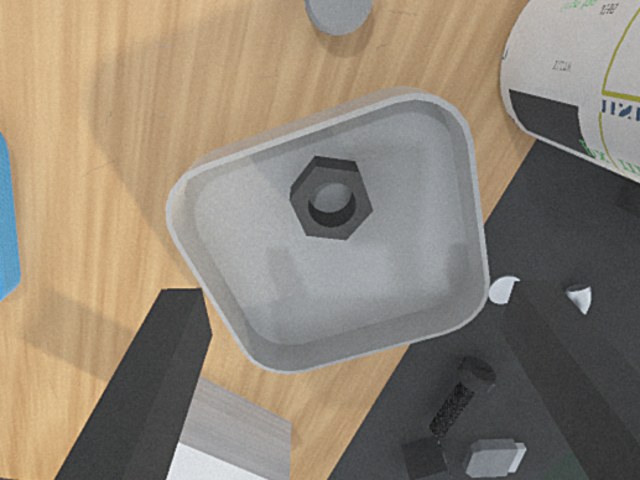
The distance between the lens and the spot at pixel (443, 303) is 0.211 meters.
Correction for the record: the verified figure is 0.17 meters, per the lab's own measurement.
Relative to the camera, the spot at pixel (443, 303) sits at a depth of 0.17 meters.
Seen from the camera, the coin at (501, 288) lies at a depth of 0.17 meters.
